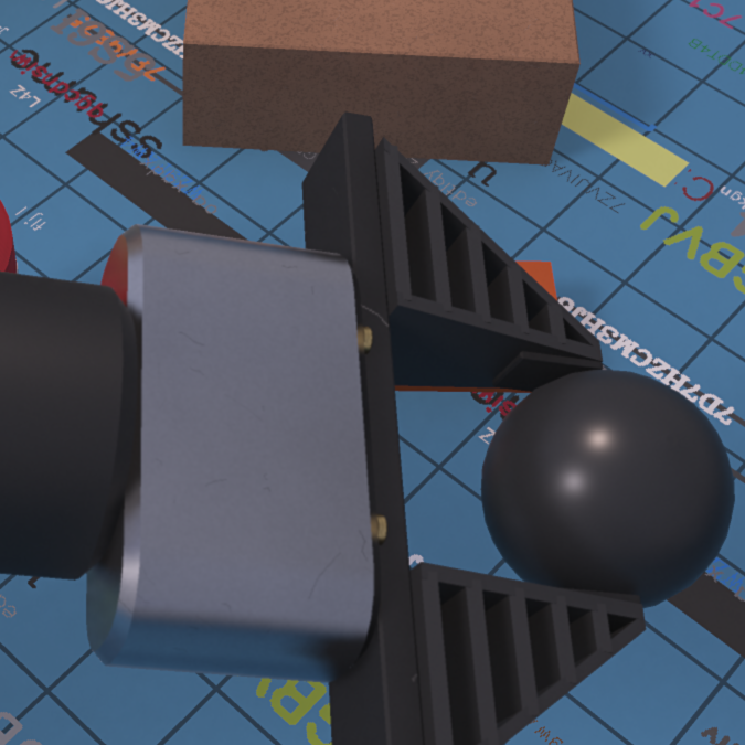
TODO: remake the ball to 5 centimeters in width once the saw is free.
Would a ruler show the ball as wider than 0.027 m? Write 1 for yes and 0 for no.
1

